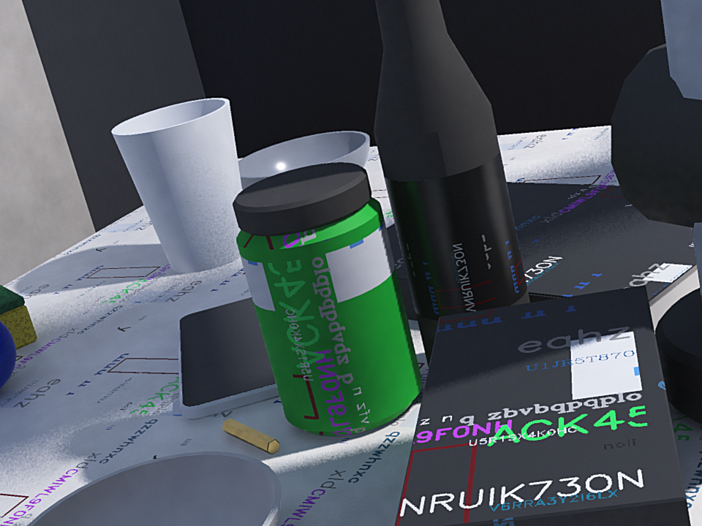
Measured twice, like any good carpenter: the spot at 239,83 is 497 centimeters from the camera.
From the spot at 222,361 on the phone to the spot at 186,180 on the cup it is 22 centimeters.
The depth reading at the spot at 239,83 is 497 centimeters.
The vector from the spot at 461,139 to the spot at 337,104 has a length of 411 centimeters.
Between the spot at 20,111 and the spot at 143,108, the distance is 355 centimeters.
